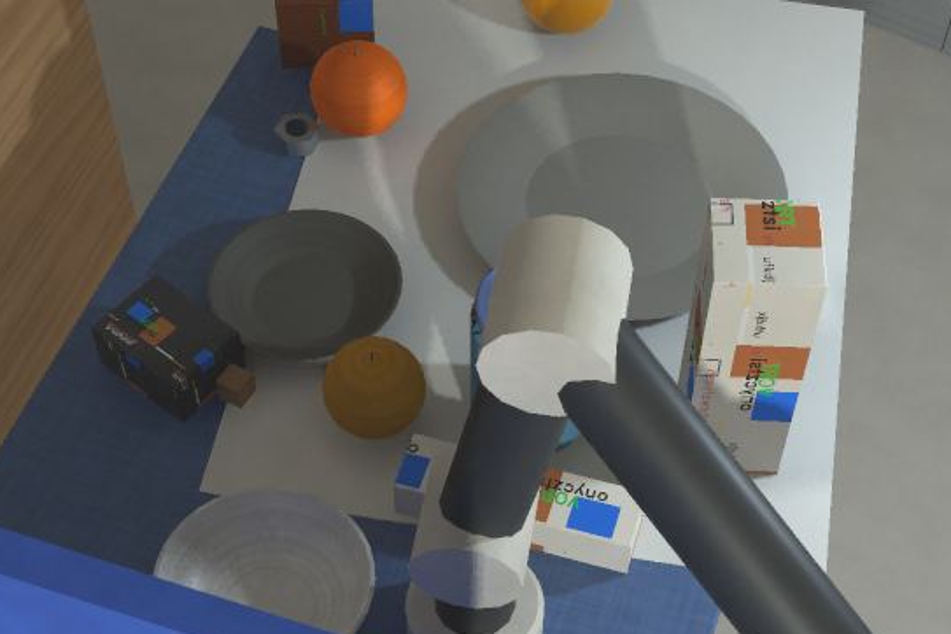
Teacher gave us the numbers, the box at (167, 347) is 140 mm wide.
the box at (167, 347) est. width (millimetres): 140
